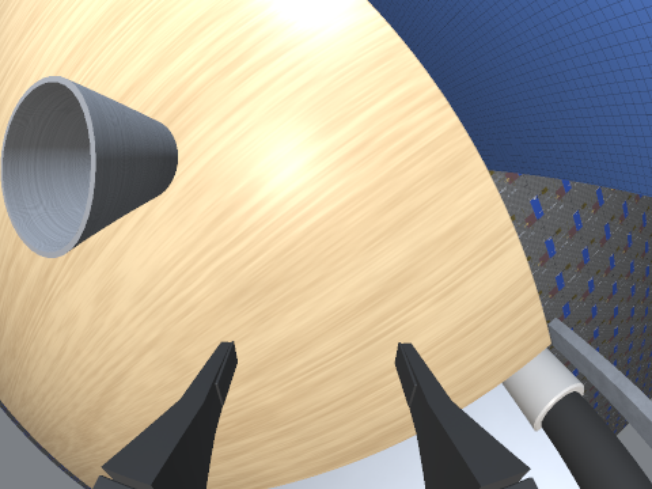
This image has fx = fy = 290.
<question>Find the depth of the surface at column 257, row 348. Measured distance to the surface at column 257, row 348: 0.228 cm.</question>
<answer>0.228 cm can't be right. It looks like about 0.228 meters.</answer>
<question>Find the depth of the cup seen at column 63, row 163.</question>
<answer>0.129 meters.</answer>
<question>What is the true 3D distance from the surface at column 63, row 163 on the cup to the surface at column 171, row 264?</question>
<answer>0.114 meters.</answer>
